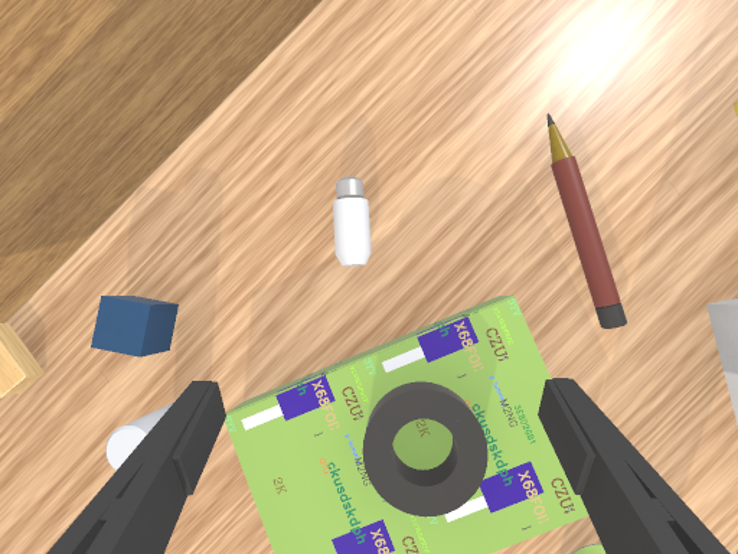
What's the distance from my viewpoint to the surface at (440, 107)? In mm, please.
255 mm.
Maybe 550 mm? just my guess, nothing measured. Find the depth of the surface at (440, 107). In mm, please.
255 mm.
